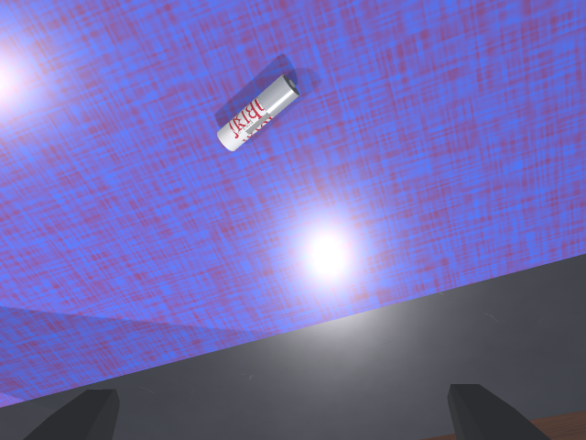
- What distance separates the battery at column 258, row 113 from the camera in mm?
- 245 millimetres.
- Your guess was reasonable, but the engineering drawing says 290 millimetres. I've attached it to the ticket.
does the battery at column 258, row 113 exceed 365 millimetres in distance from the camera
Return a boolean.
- False
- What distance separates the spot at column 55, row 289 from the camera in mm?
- 385 millimetres.
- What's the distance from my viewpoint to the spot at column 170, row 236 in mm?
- 358 millimetres.
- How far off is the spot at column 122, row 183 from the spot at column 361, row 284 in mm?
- 208 millimetres.
